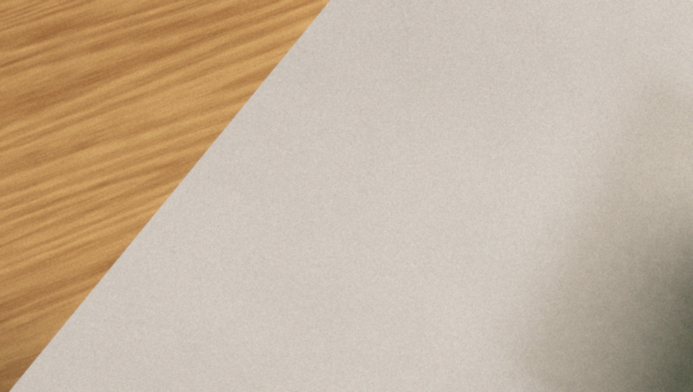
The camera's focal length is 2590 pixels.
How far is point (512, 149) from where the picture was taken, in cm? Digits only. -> 48.9
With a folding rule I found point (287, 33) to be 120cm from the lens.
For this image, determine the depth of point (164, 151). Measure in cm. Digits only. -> 115.2
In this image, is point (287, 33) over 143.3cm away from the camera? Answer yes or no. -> no
